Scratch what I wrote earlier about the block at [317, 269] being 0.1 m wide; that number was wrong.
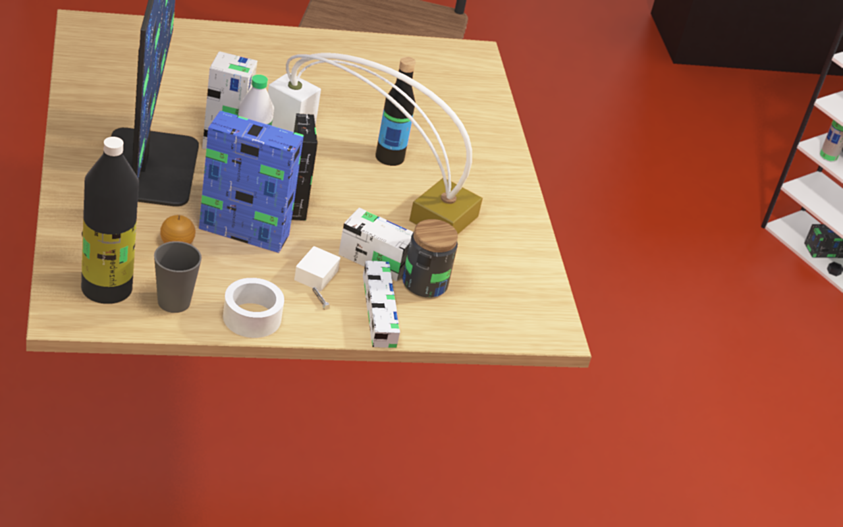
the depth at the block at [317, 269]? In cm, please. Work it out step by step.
Actual span ≈ 6.4 cm
Edge pixels: (300, 261), (333, 275)
Apparent span = √((333 - 300)² + (275 - 261)²) = 36 px
Focal length ≈ 1530 px
Depth = focal length × actual span / apparent span = 1530 × 6.4 / 36 = 272.0 cm
